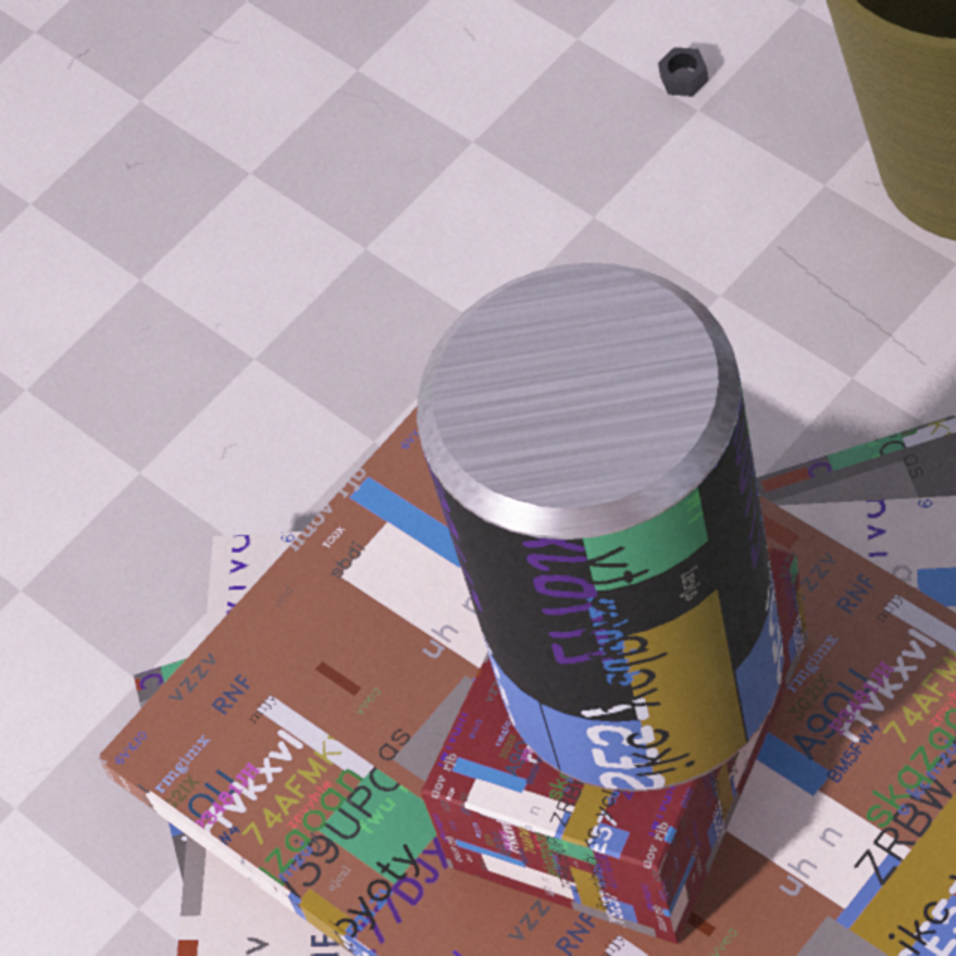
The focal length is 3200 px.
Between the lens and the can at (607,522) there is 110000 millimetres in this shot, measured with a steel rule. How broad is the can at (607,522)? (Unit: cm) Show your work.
110000 millimetres can't be right, so I'll go by the picture.
Distance: about 66.4 cm
Edge pixels: (460, 564), (757, 490)
Span in the image = sqrt((757 - 460)^2 + (564 - 490)^2) = 306 px
Physical span = distance * span in the image / focal length = 66.4 * 306 / 3200 = 6.3 cm
